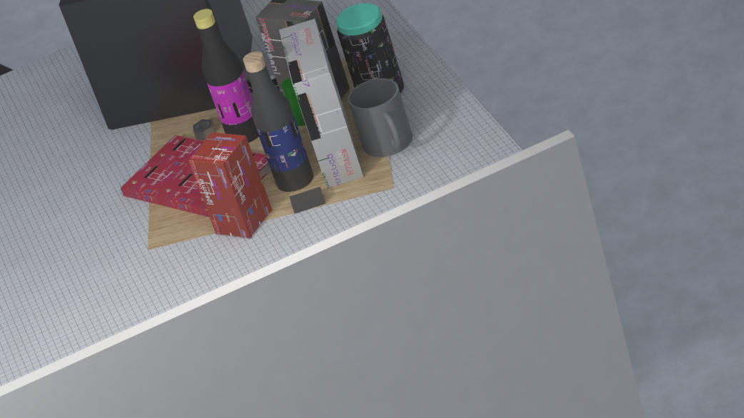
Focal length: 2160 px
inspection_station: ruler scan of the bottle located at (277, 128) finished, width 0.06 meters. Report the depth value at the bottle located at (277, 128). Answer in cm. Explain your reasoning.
Actual size ≈ 6.0 cm (your figure)
Endpoints: (255, 127), (293, 114)
Size in the image = √((293 - 255)² + (127 - 114)²) = 40 px
Depth = focal length · actual size / size in the image = 2160 · 6.0 / 40 = 324.0 cm
